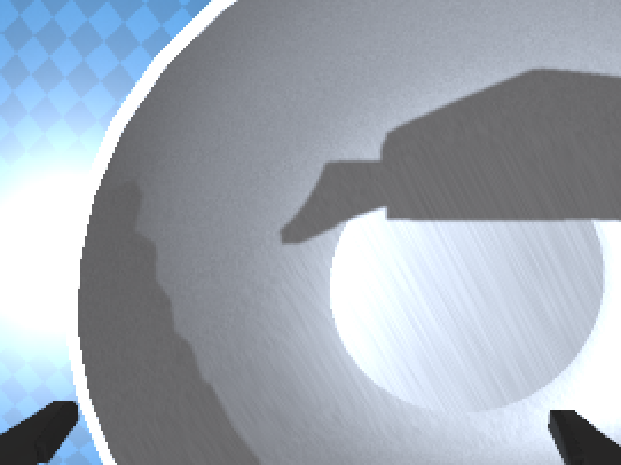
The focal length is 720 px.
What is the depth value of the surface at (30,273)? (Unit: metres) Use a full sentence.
Measured from the camera, the surface at (30,273) is 0.217 m away.

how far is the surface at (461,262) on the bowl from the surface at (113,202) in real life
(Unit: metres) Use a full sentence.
The segment joining the surface at (461,262) on the bowl and the surface at (113,202) has a length of 0.096 m.

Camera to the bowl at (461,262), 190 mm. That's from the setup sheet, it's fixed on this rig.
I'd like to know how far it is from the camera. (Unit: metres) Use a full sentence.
The camera is separated from the bowl at (461,262) by 0.19 m.

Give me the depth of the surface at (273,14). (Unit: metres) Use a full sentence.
The z-distance from the camera to the surface at (273,14) is 0.145 m.

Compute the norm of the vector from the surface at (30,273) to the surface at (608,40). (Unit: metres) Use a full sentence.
A straight line from the surface at (30,273) to the surface at (608,40) would be 0.173 m long.

